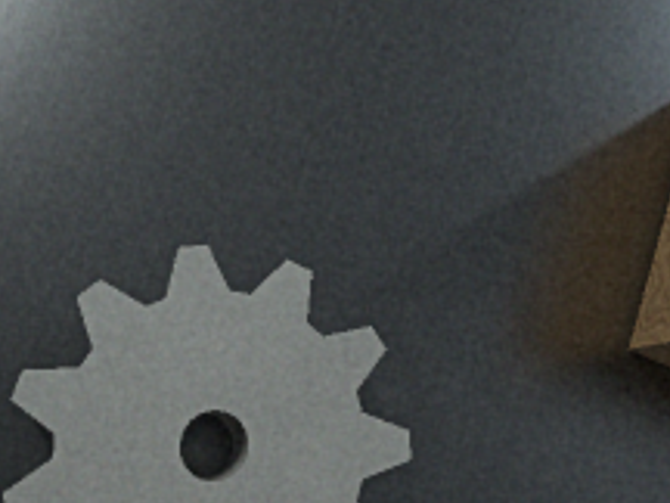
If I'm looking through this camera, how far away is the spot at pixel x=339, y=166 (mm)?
173 millimetres.
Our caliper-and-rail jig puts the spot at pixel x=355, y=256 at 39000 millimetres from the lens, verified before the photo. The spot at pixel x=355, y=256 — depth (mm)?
About 171 millimetres, going by the photo. Is 39000 millimetres a typo?
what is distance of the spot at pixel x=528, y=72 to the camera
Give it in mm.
184 millimetres.
